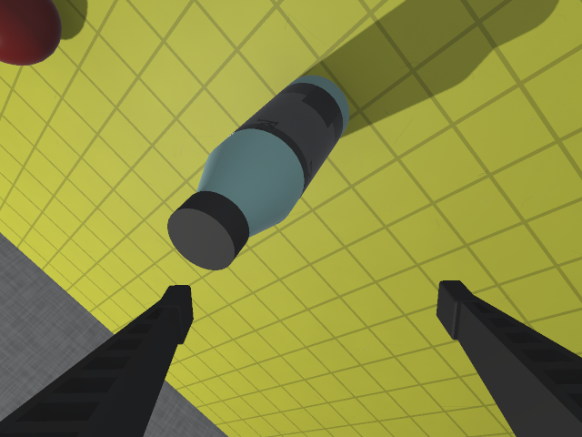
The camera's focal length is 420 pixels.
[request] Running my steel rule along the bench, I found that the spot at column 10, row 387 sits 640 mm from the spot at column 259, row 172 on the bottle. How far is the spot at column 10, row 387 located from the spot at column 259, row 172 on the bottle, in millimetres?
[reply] From the spot at column 259, row 172 on the bottle to the spot at column 10, row 387 it is 640 mm.
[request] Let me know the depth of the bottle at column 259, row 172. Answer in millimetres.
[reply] Measured from the camera, the bottle at column 259, row 172 is 176 mm away.
